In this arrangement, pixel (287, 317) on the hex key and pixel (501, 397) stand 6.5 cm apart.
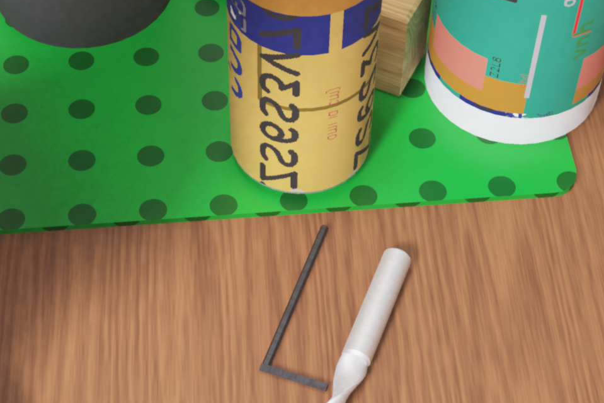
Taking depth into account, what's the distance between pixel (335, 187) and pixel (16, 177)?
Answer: about 10 cm
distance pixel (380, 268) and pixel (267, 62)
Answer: about 7.1 cm
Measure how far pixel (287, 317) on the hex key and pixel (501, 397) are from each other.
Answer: 6.5 cm
